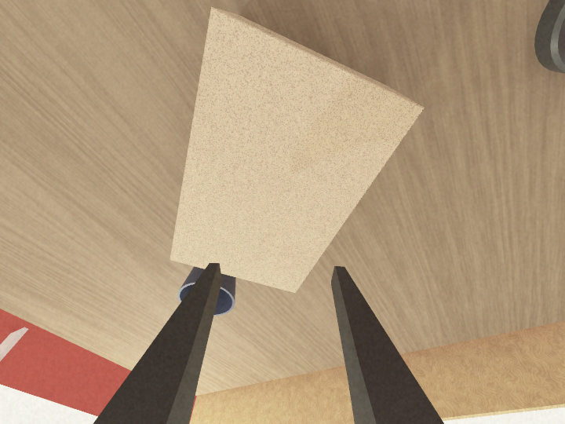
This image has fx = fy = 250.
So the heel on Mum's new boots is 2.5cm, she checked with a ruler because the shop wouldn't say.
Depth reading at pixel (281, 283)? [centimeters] 29.4 cm
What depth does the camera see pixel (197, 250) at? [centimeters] 26.4 cm
